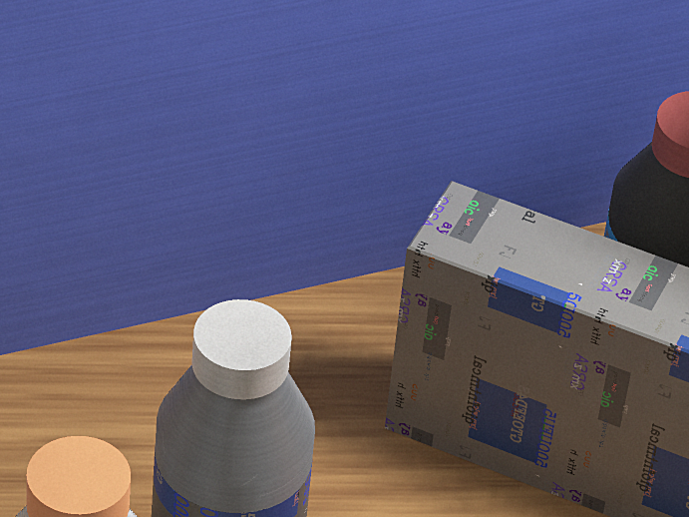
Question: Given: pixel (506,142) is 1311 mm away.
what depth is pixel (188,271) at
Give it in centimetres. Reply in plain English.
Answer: 129.5 cm from the camera.

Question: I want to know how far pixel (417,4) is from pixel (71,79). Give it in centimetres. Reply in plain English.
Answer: Straight line: 13.5 cm.

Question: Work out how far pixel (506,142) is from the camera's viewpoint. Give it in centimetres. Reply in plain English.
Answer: From what you told me, 131.1 cm.

